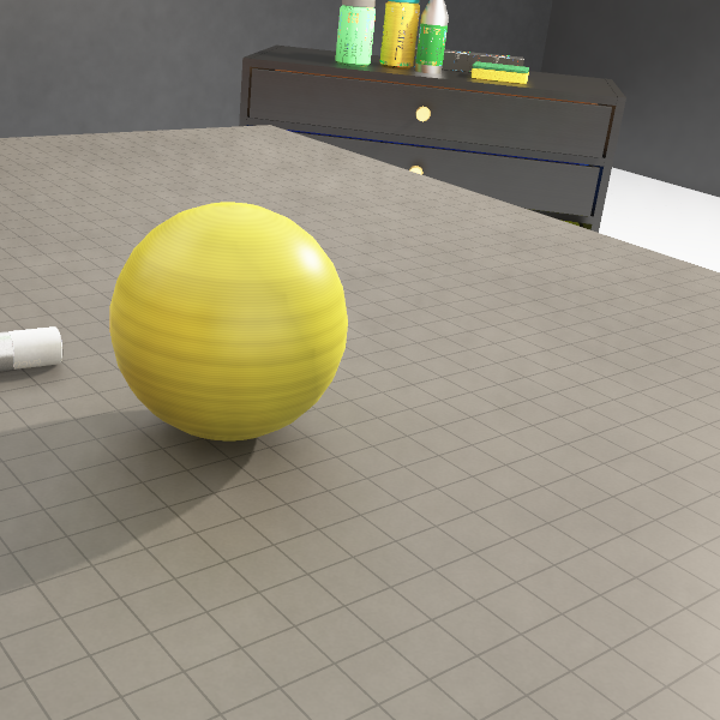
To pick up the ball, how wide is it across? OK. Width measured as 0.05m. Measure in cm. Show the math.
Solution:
True span = 5.0 cm (from the question)
Answer: 5.0 cm
